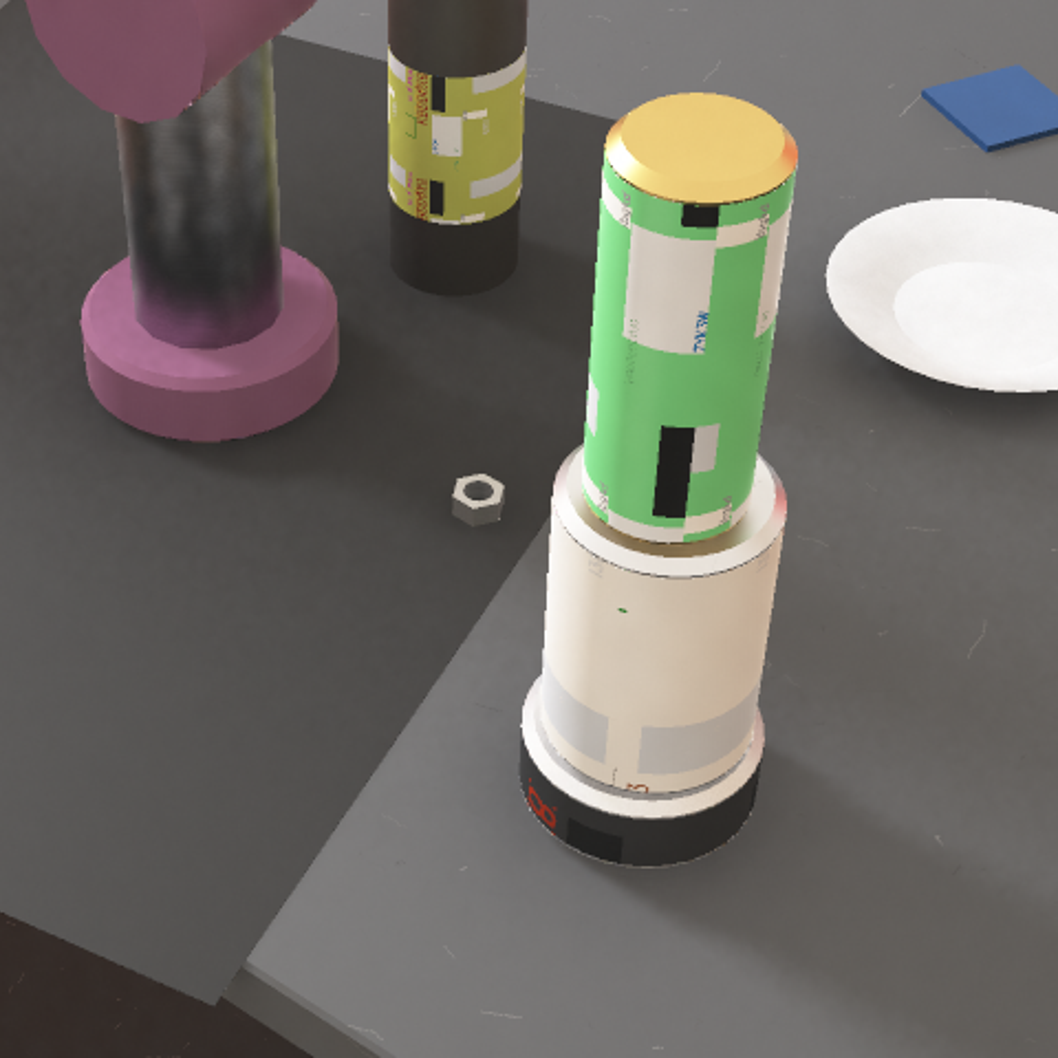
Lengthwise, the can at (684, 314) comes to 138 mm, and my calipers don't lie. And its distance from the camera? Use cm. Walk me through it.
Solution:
Real size = 13.8 cm (given)
Edge pixels: (648, 540), (709, 93)
Size in pixels = √((709 - 648)² + (540 - 93)²) = 451 px
Focal length ≈ 2270 px
Depth = focal length × real size / size in pixels = 2270 × 13.8 / 451 = 69.5 cm
